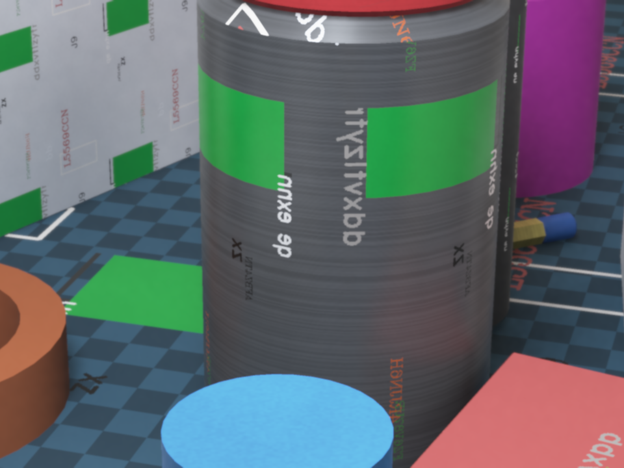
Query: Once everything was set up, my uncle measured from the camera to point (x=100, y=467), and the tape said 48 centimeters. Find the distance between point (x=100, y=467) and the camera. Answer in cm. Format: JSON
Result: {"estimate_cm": 48}
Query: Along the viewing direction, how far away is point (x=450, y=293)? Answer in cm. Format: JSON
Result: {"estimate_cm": 44.6}
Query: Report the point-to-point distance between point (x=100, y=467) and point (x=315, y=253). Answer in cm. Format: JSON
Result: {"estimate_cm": 9.8}
